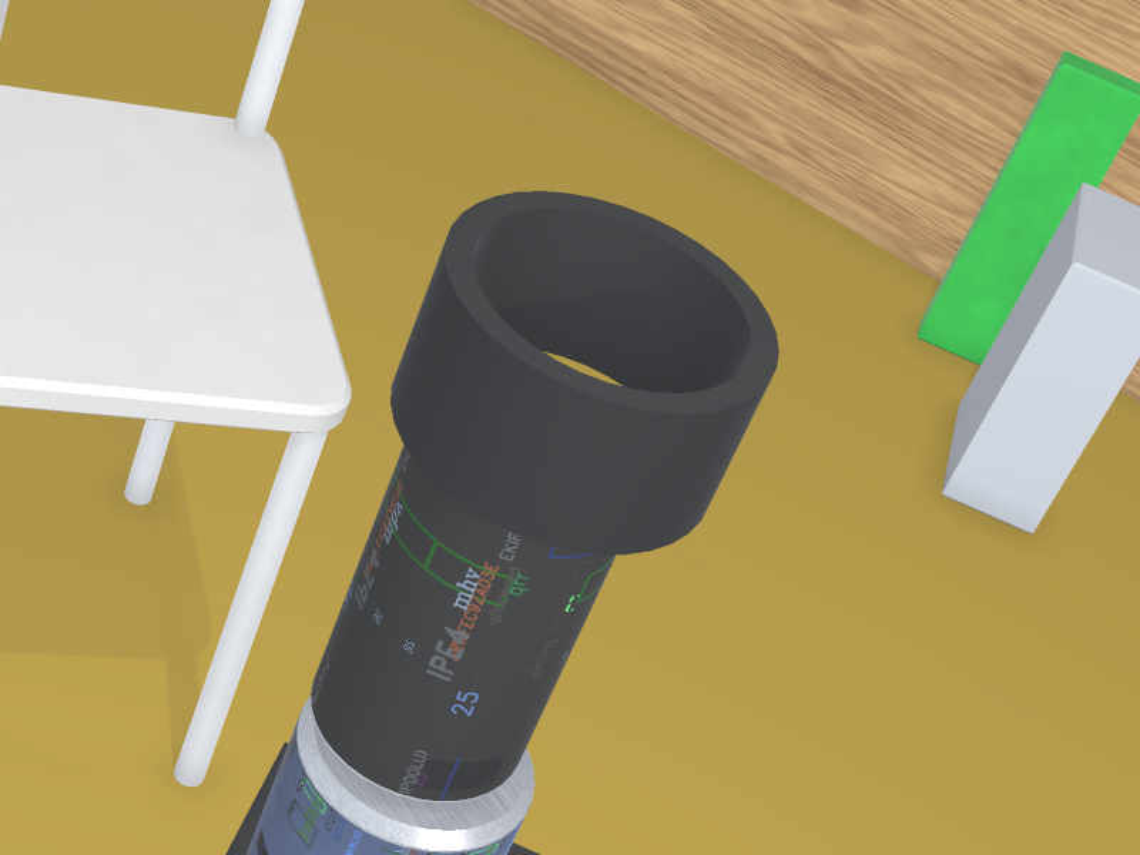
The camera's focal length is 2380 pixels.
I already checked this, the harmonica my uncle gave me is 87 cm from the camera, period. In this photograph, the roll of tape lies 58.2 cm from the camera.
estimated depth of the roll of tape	58.2 cm
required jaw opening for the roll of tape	8.8 cm
